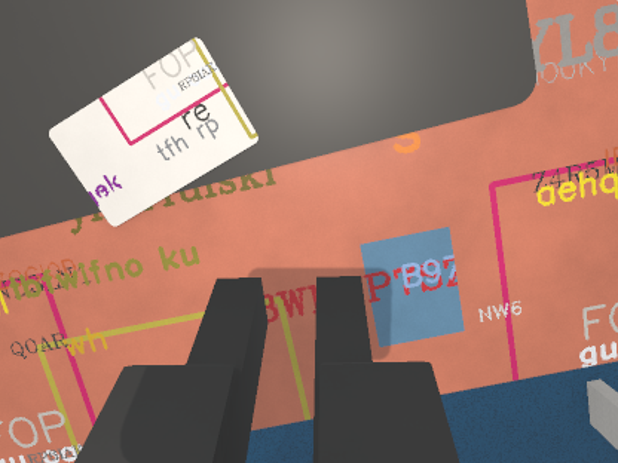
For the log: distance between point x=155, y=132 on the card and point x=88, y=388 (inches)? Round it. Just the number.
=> 6
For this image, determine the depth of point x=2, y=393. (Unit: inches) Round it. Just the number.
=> 8
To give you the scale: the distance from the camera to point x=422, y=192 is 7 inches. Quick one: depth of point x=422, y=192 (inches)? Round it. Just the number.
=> 7
